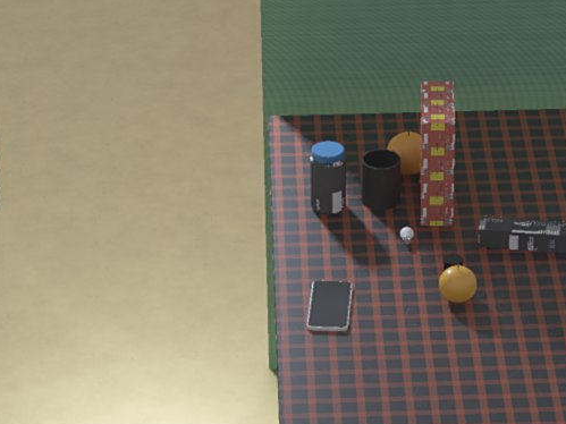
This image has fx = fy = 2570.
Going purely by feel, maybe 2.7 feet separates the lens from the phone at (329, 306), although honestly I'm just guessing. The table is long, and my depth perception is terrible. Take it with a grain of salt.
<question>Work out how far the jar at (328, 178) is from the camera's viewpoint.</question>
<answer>15.4 feet</answer>
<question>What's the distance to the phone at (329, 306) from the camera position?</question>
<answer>14.7 feet</answer>
